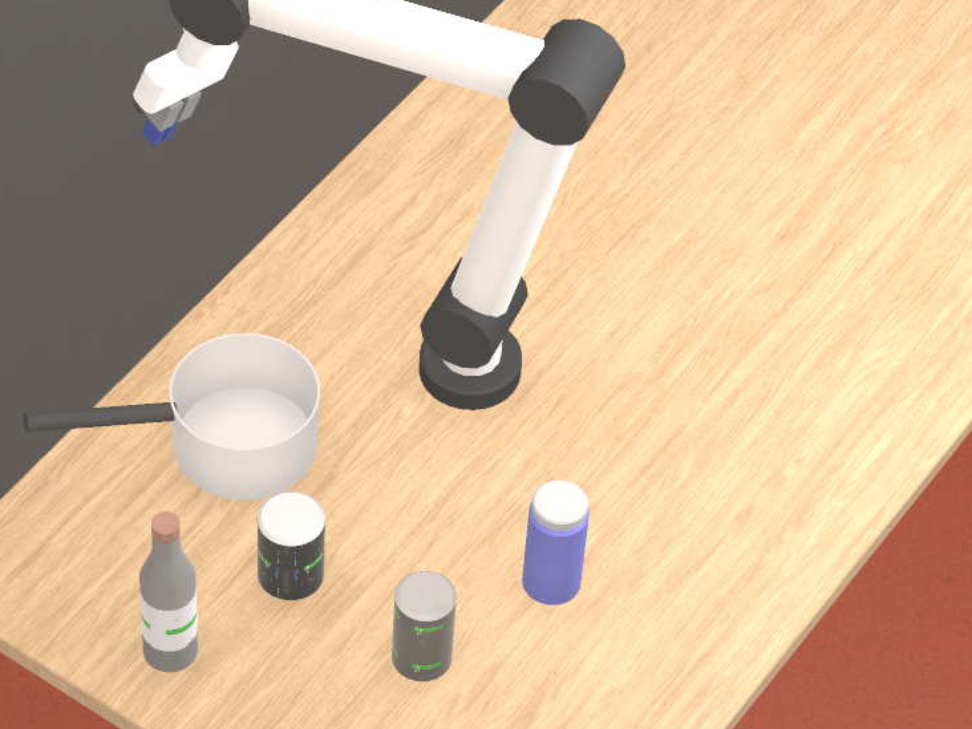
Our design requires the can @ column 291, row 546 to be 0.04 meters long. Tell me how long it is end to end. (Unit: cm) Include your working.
Depth ≈ 380.8 cm
Edge pixels: (291, 491), (291, 599)
Size in the image = 599 − 491 = 108 px
Focal length ≈ 3470 px
Actual size = depth × size in the image / focal length = 380.8 × 108 / 3470 = 11.9 cm
